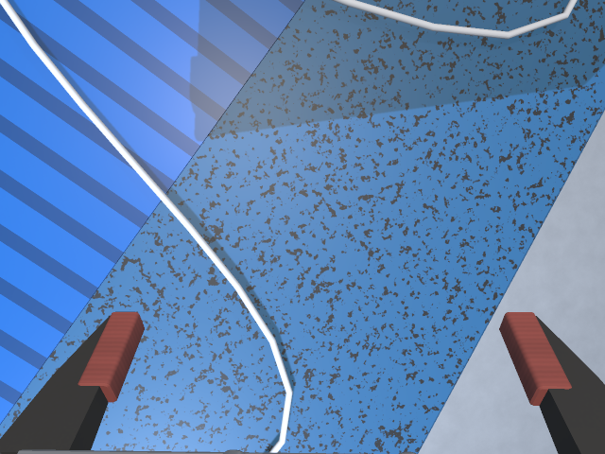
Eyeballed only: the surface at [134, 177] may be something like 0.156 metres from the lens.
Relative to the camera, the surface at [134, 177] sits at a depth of 0.196 metres.
